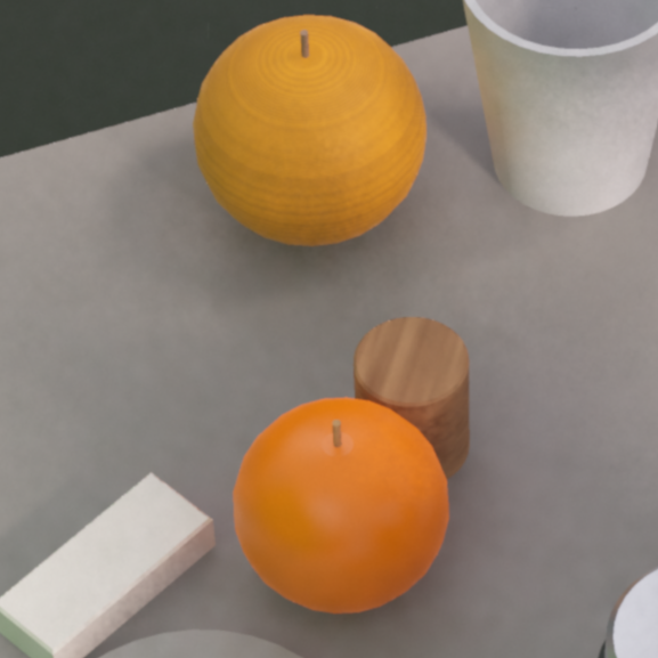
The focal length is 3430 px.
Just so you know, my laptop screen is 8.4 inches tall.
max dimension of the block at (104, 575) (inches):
3
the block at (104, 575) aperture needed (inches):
1
